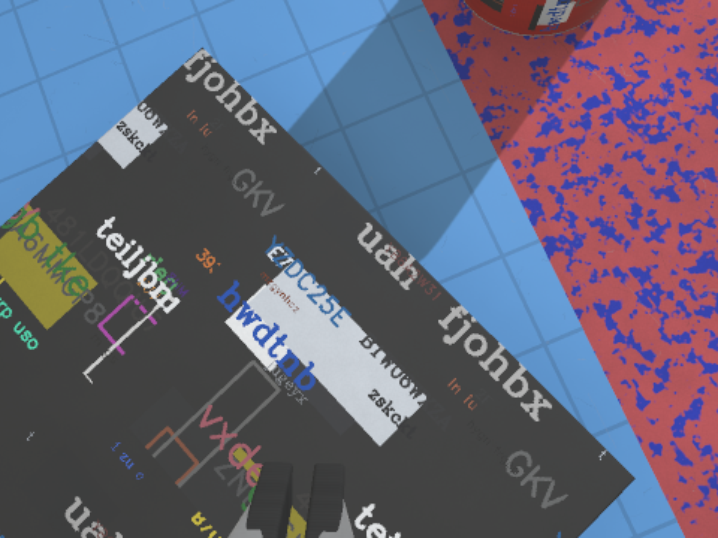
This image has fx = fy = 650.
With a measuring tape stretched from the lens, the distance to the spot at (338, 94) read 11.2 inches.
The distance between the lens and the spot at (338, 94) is 11.2 inches.
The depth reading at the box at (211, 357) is 9.3 inches.
